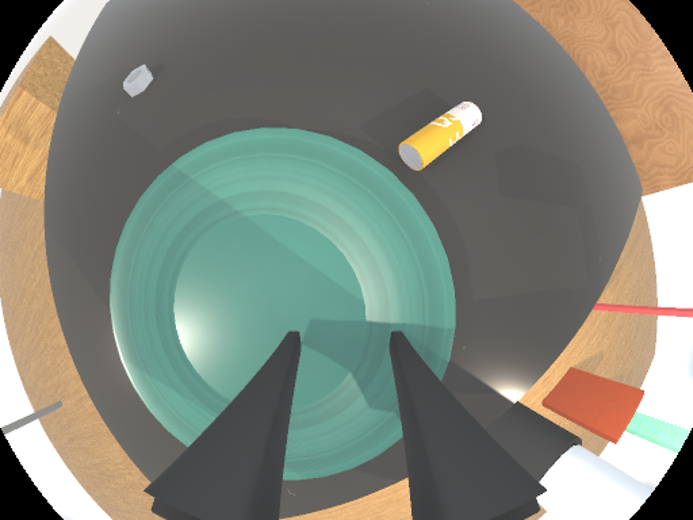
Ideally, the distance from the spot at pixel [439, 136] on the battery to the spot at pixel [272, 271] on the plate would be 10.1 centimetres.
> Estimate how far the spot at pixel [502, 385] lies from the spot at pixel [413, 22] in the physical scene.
Approximately 31.4 centimetres.
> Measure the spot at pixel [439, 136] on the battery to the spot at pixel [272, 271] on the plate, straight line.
Approximately 11.3 centimetres.
